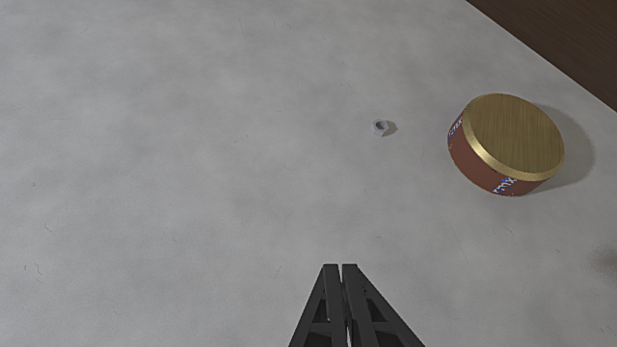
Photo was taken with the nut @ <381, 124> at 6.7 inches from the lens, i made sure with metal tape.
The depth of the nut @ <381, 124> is 6.7 inches.
